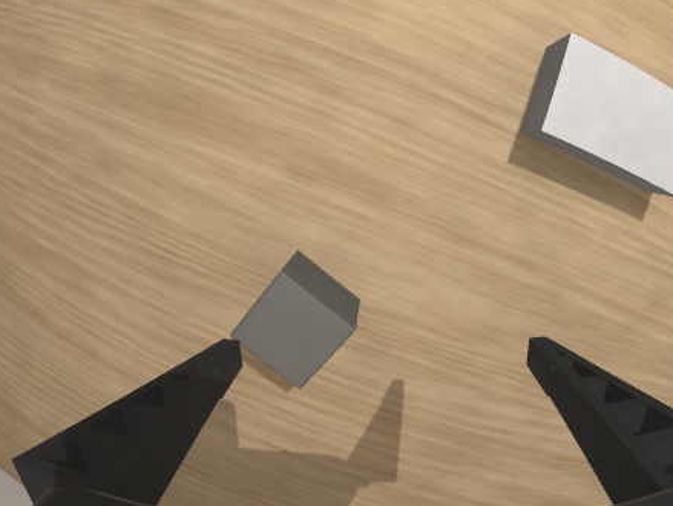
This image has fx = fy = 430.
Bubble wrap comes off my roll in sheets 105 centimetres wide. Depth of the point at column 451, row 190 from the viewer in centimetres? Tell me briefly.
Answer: Depth: 21.8 centimetres.
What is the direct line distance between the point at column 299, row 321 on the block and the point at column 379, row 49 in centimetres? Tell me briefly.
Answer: About 14.3 centimetres.
